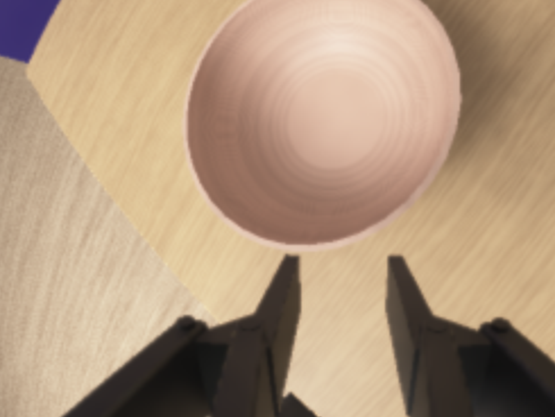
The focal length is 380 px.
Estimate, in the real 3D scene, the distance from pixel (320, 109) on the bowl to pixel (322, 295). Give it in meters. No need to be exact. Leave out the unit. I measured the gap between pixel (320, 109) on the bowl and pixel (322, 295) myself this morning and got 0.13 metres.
0.13

